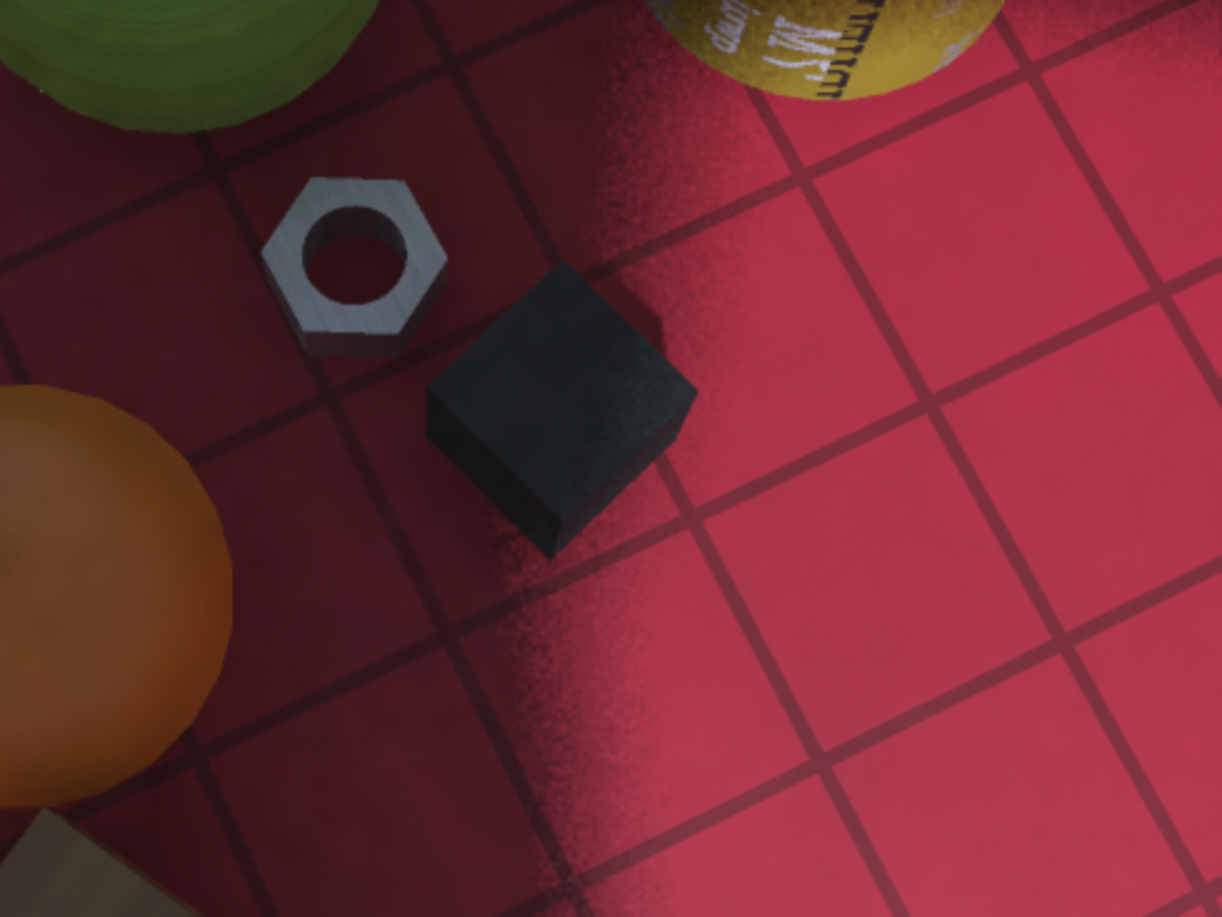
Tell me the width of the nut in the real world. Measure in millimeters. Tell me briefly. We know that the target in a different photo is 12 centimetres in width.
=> Just about 28 mm.
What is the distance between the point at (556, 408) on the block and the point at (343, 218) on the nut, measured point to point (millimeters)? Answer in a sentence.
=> My estimate is 54 mm.
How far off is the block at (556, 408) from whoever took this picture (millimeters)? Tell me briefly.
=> Estimated at 324 mm.
